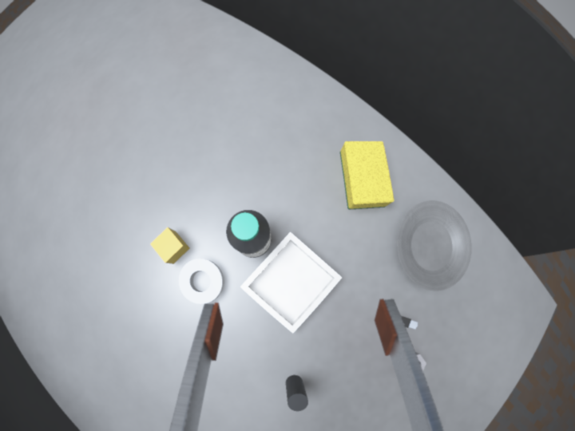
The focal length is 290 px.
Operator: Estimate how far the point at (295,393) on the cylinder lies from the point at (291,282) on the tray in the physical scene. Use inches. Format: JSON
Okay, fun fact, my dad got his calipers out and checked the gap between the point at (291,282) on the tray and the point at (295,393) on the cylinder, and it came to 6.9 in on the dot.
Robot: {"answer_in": 6.9}
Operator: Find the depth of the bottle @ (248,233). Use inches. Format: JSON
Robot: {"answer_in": 13.3}
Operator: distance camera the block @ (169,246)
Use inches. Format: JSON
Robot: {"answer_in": 16.5}
